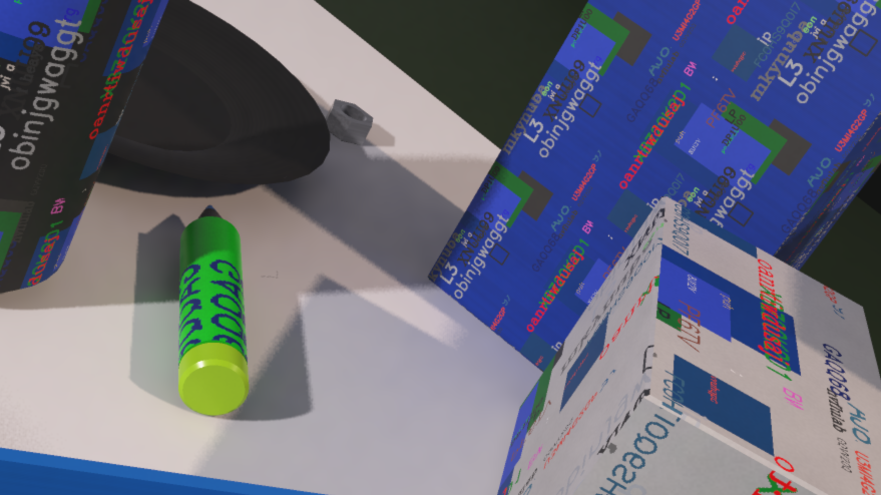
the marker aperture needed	0.6 in
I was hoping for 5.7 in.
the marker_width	0.6 in
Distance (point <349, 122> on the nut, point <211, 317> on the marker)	7.2 in
